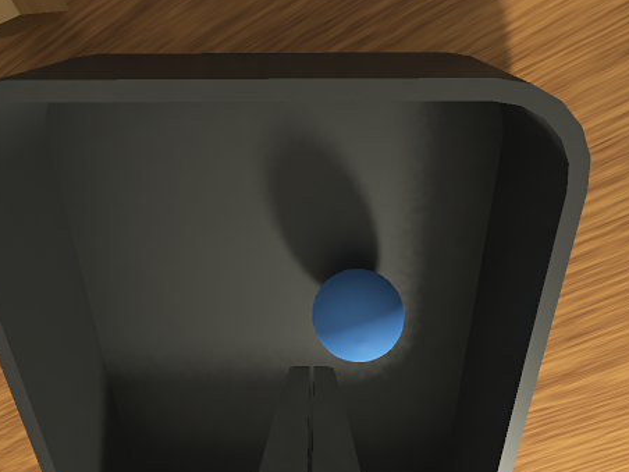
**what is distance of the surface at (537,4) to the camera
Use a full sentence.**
The range from the camera to the surface at (537,4) is 0.184 m.

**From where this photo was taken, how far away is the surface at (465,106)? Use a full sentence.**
Along the camera's viewing axis, the surface at (465,106) is 0.2 m out.

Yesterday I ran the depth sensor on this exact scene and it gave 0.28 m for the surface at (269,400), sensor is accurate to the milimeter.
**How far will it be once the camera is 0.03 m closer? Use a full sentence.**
It works out to 0.25 m.

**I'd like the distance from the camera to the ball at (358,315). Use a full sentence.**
Seen from the camera, the ball at (358,315) lies at a depth of 0.203 m.

